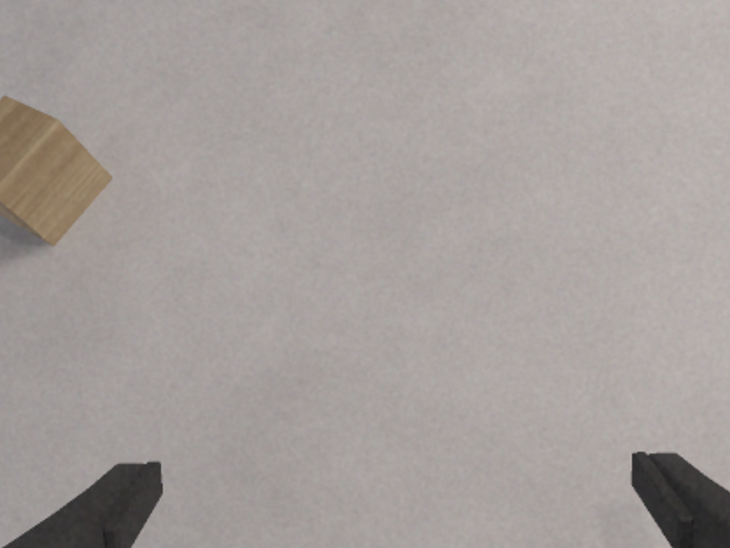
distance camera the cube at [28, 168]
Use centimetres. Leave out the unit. 22.1
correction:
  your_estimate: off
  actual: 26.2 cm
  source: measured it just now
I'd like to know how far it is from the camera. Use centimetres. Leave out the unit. 26.2
